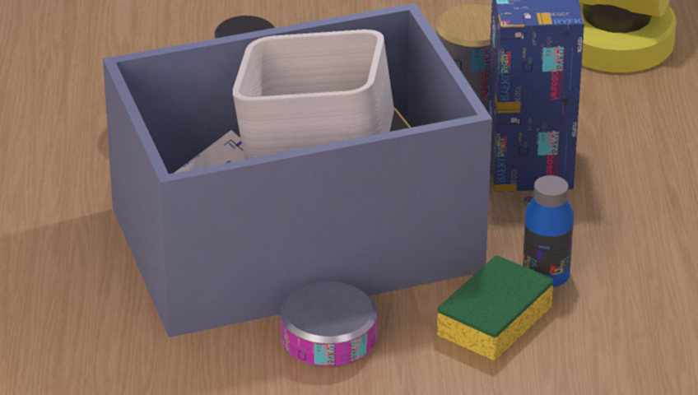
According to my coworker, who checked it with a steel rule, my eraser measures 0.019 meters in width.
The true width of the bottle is 0.04 meters.
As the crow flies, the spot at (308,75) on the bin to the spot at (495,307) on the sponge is 0.29 meters.
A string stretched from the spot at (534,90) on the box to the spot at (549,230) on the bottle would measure 0.16 meters.
